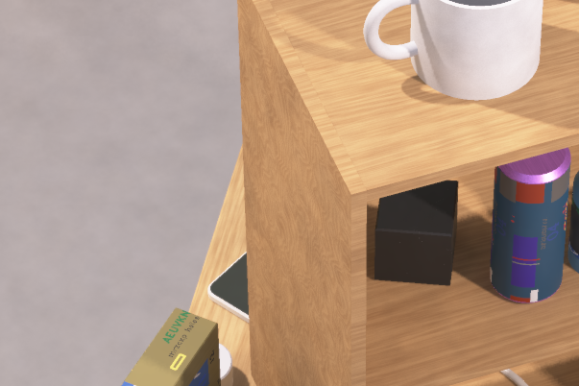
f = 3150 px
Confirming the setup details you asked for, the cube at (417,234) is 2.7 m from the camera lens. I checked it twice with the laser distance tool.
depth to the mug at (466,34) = 2.5 m
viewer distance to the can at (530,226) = 2.7 m
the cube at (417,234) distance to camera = 2.7 m
